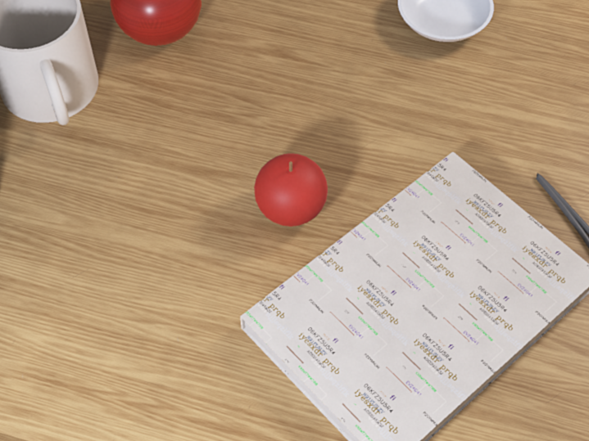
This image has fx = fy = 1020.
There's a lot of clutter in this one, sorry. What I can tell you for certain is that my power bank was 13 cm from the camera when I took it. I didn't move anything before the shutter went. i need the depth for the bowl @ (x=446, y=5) Roughly 97.3 cm.
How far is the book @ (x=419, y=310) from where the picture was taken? Roughly 77.8 cm.
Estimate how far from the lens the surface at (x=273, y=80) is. Roughly 92.8 cm.
